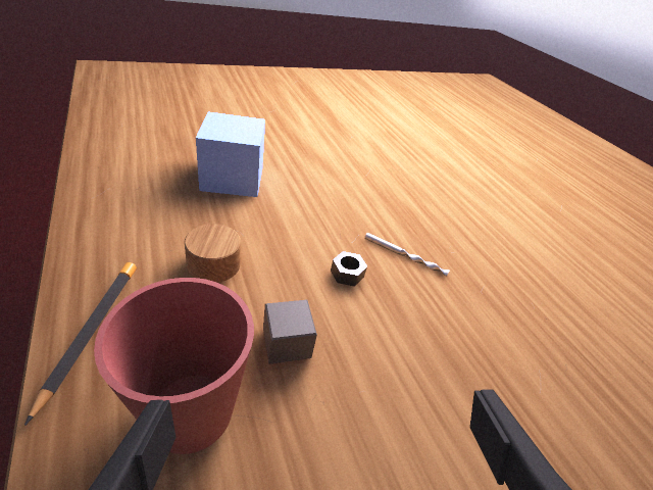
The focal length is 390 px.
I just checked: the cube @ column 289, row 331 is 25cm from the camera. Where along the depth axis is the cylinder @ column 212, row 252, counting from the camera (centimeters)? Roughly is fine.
Roughly 30cm
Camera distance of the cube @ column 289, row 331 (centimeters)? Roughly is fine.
25cm
